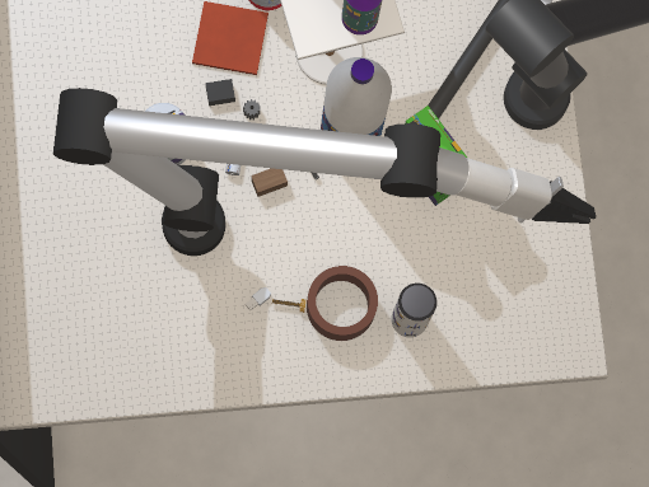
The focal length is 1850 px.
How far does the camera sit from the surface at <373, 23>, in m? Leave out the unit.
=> 2.48
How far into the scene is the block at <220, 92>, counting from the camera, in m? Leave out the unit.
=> 2.7
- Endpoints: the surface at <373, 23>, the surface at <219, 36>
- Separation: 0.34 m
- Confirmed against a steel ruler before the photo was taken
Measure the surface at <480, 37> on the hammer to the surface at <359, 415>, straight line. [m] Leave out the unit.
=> 1.02
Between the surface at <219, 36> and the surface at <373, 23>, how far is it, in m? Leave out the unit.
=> 0.34
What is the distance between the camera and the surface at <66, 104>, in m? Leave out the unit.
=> 2.24
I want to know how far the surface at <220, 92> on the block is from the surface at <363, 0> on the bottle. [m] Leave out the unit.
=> 0.38
